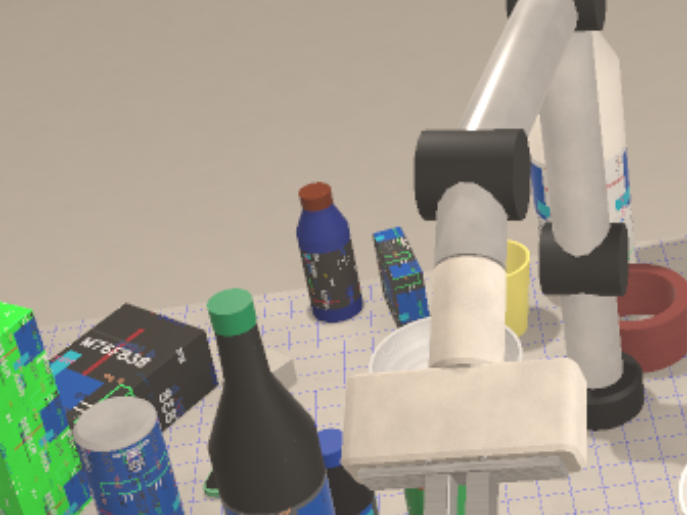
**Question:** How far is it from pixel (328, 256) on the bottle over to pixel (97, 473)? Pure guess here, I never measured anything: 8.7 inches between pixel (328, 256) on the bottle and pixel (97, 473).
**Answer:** Just about 13.6 inches.

